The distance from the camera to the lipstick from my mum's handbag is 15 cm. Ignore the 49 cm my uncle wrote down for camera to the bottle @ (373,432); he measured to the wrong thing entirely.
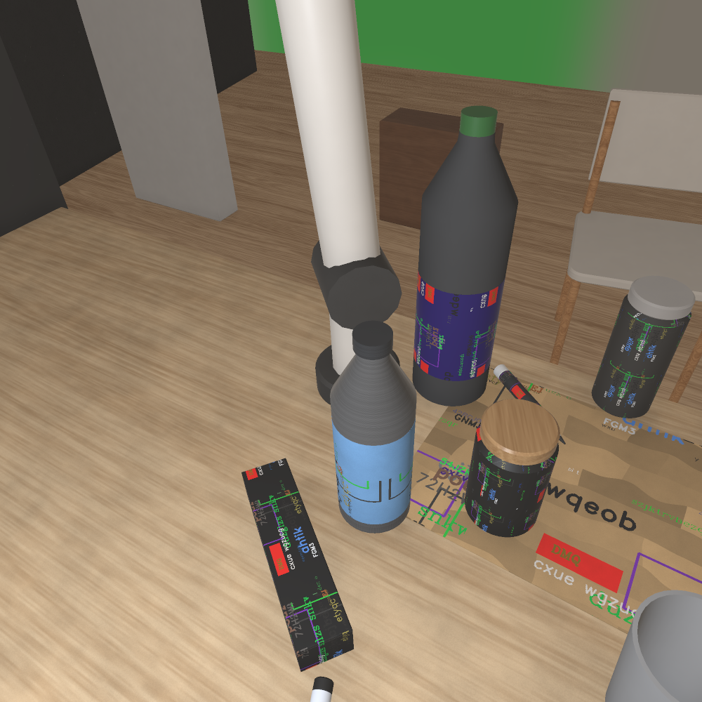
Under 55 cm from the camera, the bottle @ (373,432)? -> yes
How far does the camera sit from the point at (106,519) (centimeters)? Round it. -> around 54 cm
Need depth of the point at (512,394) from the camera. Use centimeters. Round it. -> around 65 cm
